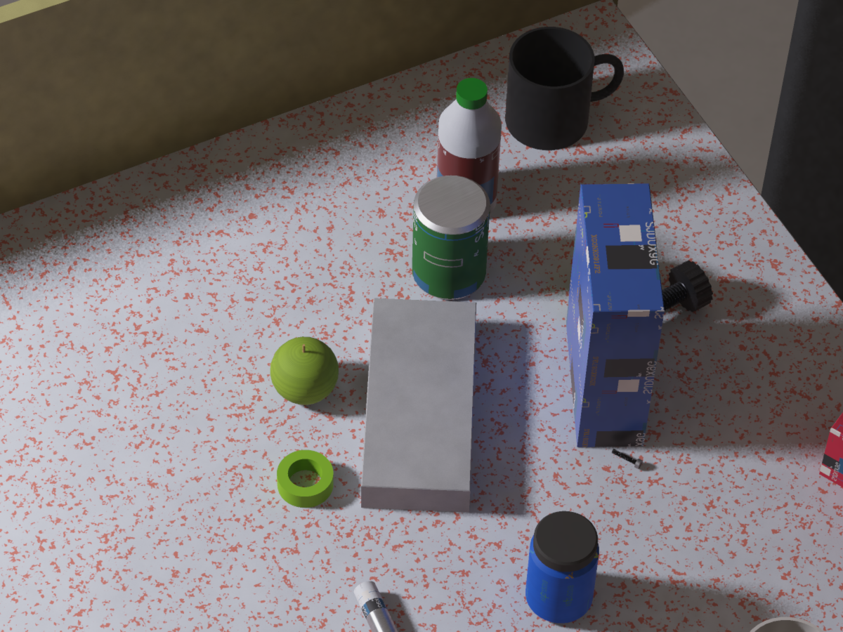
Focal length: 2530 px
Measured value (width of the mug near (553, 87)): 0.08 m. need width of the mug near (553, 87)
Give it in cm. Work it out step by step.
Physical size ≈ 8.0 cm, as given
So the width is 8.0 cm.
